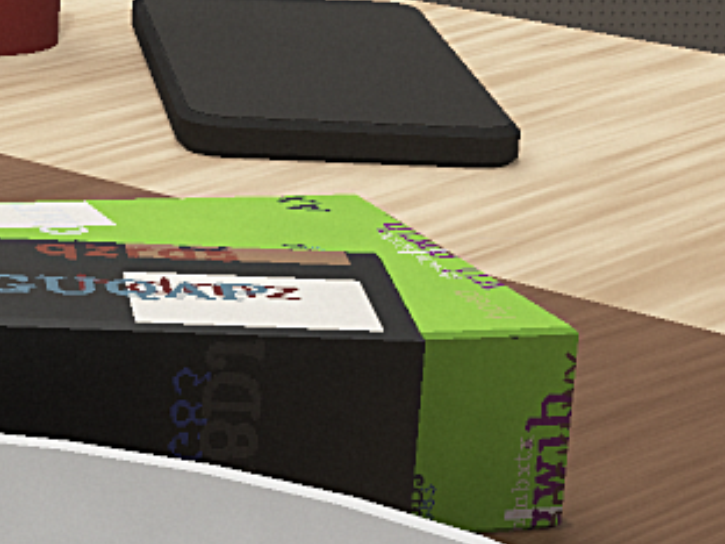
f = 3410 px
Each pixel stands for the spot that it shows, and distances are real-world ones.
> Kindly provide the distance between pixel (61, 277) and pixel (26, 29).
36.3 centimeters
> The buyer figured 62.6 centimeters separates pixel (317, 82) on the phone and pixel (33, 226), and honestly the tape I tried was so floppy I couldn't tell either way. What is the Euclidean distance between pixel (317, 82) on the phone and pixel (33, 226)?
23.2 centimeters
